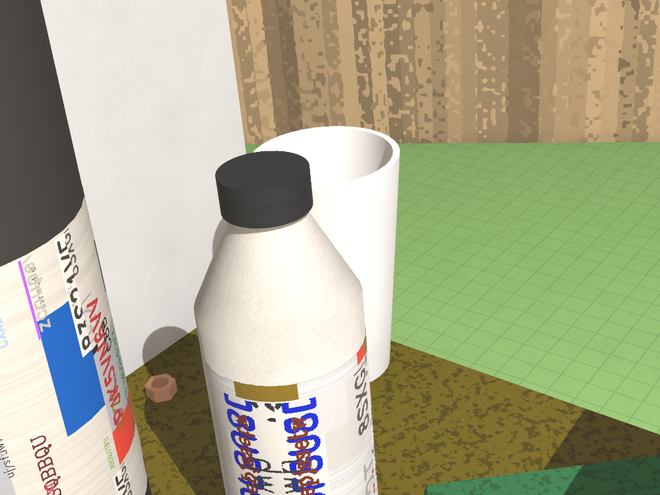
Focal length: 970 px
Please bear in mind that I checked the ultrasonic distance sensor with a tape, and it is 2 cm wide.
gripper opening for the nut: 1.4 cm
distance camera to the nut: 46.1 cm
